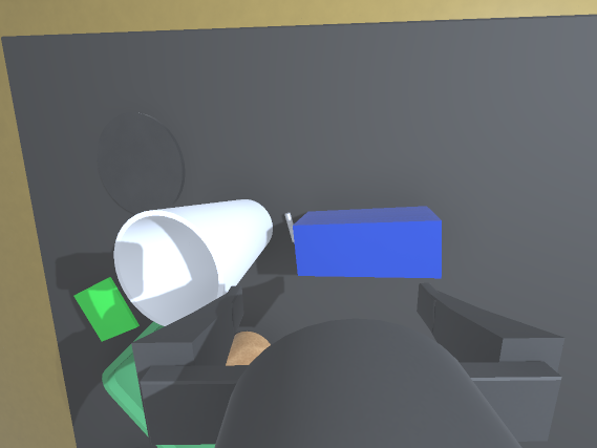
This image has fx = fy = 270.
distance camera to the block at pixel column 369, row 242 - 17.2 cm
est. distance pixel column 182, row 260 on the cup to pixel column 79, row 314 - 24.4 cm
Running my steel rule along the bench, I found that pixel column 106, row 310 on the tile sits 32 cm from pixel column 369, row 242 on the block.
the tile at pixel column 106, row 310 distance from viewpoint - 32 cm
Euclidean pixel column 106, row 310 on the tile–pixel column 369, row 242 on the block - 32 cm
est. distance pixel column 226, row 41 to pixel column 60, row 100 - 18.9 cm
